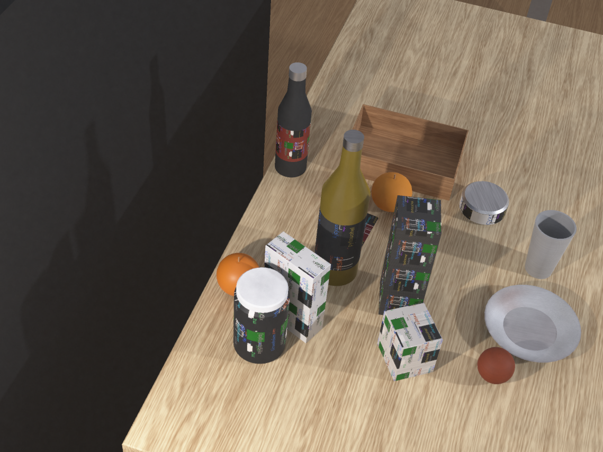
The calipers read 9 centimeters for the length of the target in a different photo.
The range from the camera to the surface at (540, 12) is 329 centimeters.
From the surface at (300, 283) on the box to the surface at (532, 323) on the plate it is 41 centimeters.
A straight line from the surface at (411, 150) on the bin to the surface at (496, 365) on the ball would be 53 centimeters long.
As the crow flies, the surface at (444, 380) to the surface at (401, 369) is 8 centimeters.
